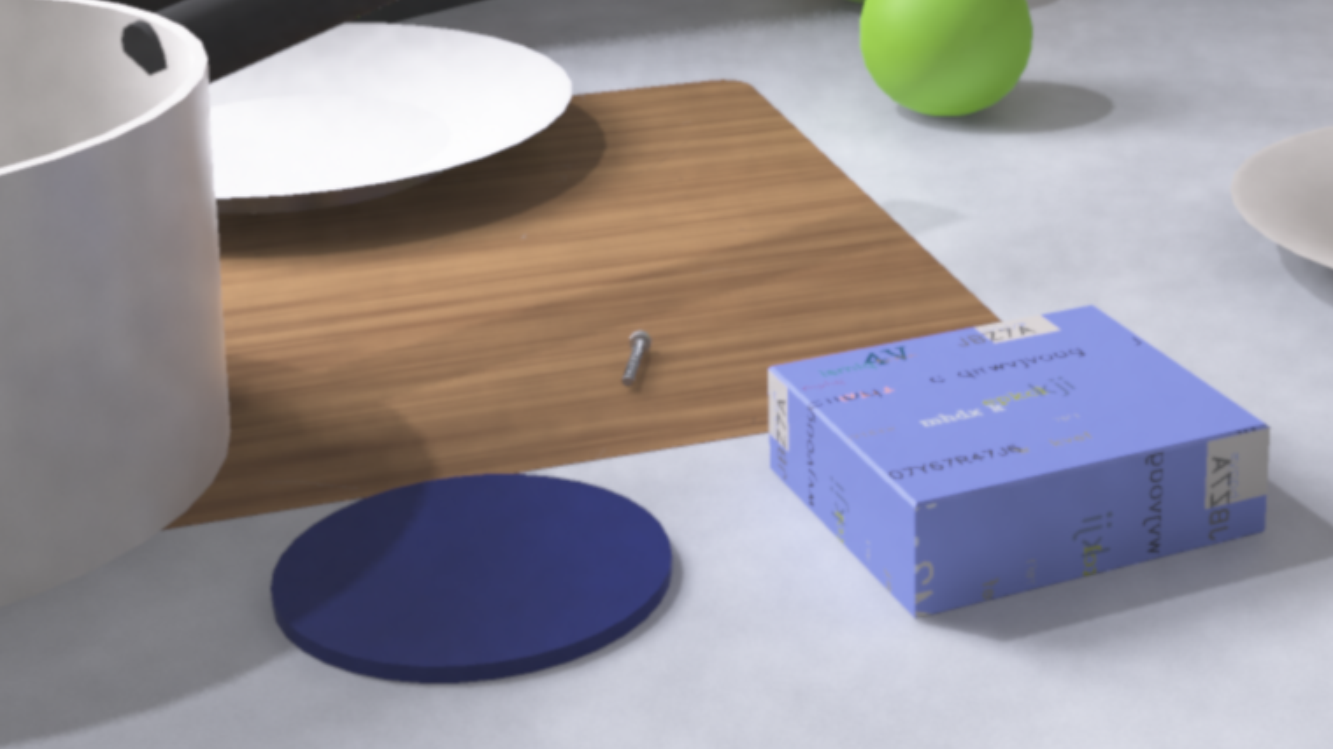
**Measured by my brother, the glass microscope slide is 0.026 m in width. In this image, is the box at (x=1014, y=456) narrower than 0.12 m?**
yes

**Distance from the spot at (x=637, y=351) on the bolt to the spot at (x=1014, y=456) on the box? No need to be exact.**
0.14 m

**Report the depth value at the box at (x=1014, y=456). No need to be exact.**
0.51 m

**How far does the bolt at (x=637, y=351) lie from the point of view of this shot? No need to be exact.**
0.62 m

